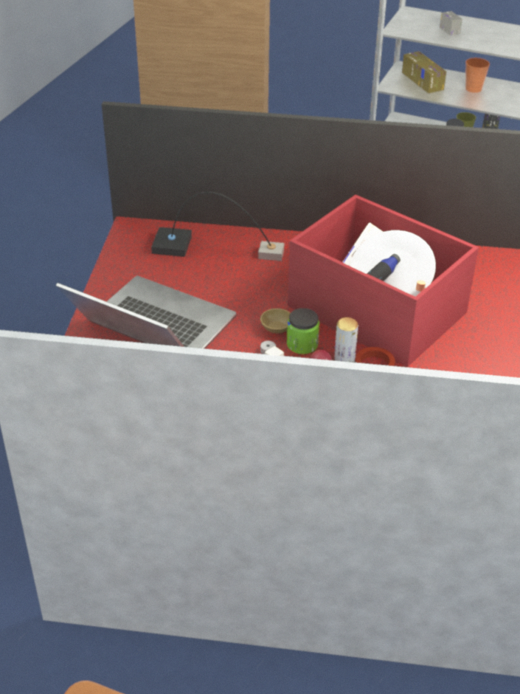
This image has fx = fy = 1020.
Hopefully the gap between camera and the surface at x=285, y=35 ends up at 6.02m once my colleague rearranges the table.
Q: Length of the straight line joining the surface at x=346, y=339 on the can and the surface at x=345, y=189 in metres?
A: roughly 0.62m
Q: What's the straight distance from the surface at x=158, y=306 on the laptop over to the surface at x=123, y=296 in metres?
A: roughly 0.11m
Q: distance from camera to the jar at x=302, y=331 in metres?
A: roughly 2.64m
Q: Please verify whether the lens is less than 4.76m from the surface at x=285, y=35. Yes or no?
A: no
